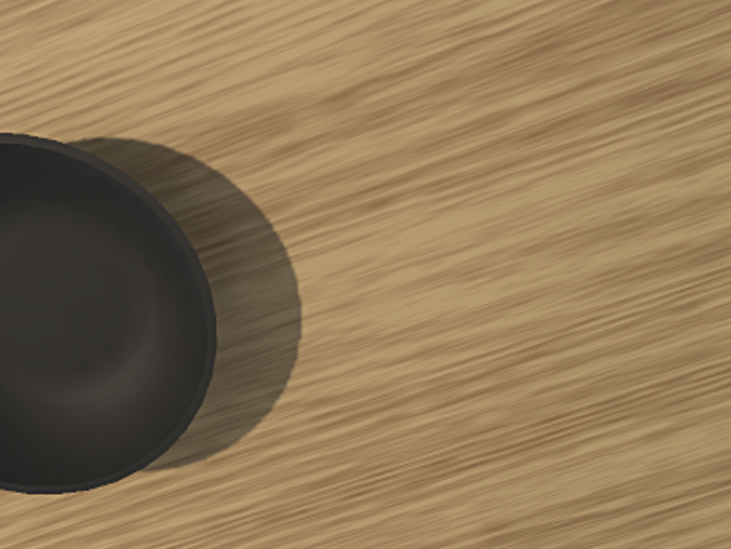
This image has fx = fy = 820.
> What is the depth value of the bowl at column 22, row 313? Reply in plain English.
About 274 millimeters.
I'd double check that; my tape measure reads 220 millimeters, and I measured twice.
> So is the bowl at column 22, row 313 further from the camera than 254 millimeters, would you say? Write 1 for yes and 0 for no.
0
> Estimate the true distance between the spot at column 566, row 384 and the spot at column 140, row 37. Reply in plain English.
145 millimeters
